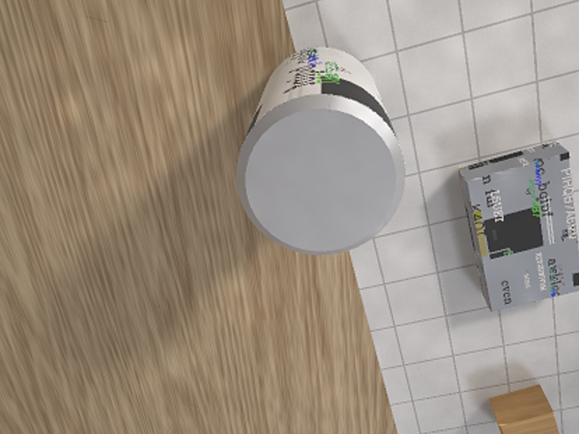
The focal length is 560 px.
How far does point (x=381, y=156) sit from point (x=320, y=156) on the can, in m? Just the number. 0.022
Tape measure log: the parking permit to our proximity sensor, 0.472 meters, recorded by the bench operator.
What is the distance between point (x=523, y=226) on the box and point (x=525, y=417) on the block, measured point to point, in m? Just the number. 0.149
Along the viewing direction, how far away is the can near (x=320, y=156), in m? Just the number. 0.212
